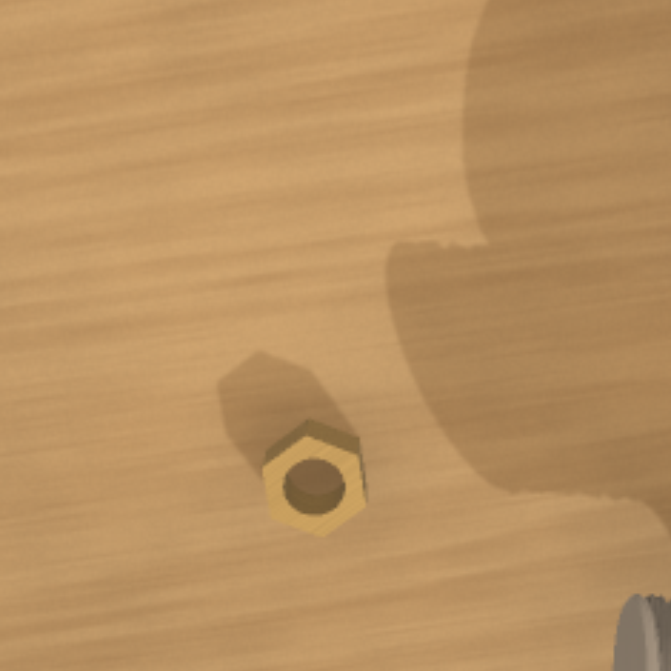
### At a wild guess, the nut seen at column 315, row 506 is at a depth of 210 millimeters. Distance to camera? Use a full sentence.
The z-distance from the camera to the nut seen at column 315, row 506 is 207 millimeters.

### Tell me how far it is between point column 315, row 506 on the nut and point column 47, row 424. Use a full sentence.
From point column 315, row 506 on the nut to point column 47, row 424 it is 48 millimeters.

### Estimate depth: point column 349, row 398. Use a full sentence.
The camera is separated from point column 349, row 398 by 206 millimeters.

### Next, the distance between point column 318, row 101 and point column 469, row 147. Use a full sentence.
Measured in 3D, the distance from point column 318, row 101 to point column 469, row 147 is 25 millimeters.

